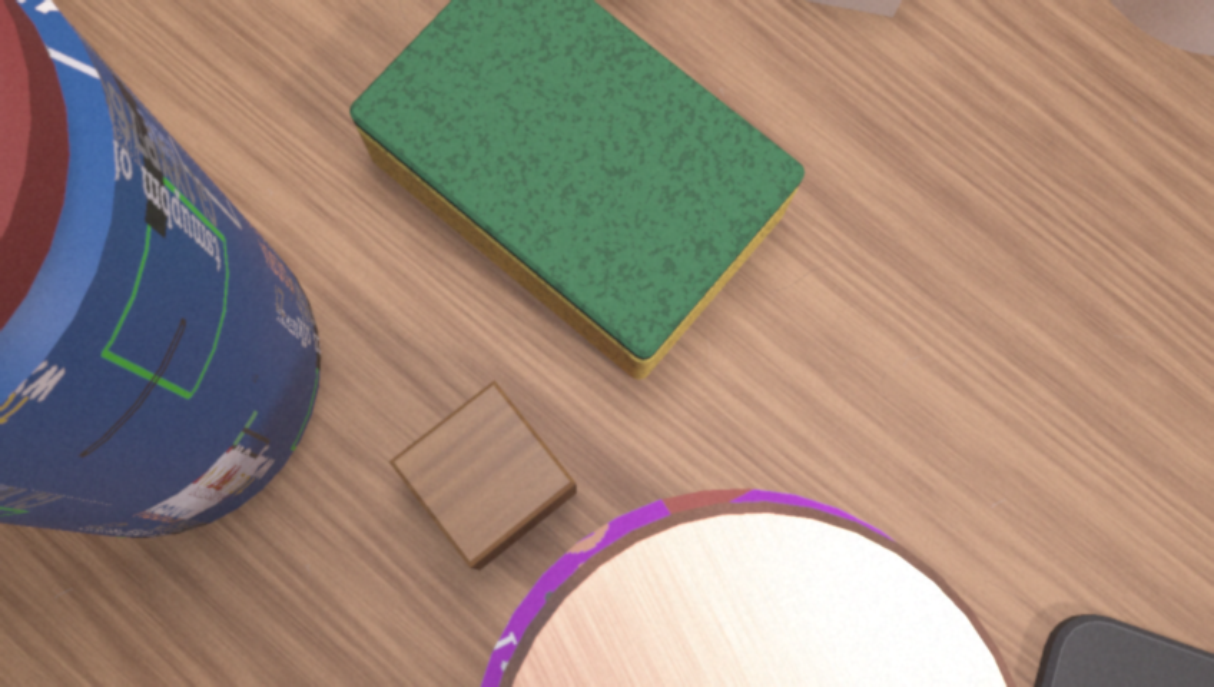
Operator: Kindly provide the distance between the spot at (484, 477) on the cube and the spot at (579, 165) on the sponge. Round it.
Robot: 7 centimeters or so.
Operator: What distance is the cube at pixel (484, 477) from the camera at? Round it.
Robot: 26 centimeters.
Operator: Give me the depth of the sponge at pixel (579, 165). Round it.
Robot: The sponge at pixel (579, 165) sits about 27 centimeters away.
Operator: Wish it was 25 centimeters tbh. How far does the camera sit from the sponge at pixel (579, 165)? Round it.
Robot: Approximately 27 centimeters.
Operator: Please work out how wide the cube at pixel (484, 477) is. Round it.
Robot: I'd say 3 centimeters.
